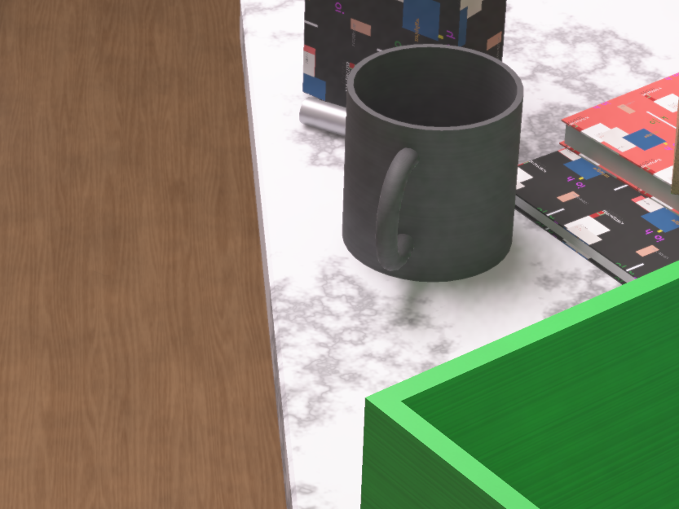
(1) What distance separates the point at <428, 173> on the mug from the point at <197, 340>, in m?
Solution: 1.355 meters
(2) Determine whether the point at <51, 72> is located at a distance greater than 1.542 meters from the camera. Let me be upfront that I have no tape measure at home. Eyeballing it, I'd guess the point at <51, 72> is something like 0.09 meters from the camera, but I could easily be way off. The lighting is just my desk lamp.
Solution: yes
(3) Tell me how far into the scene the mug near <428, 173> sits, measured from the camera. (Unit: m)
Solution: 1.122 meters
